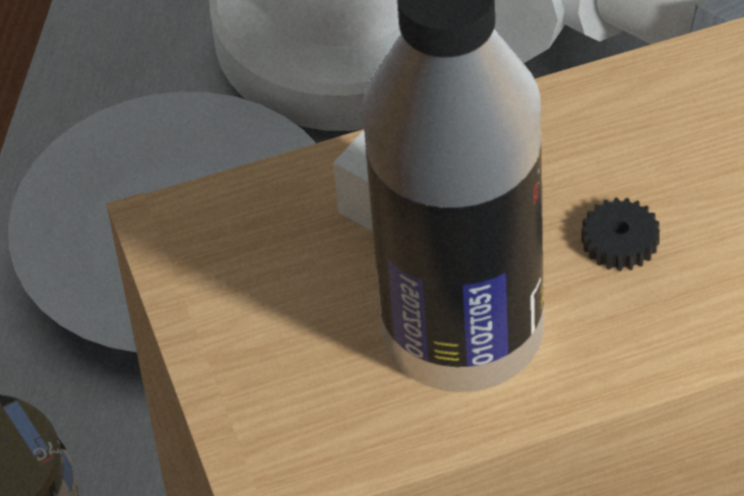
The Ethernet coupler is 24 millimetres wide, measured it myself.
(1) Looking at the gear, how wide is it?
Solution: 28 millimetres
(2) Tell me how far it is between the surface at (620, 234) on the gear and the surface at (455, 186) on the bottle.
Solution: 134 millimetres
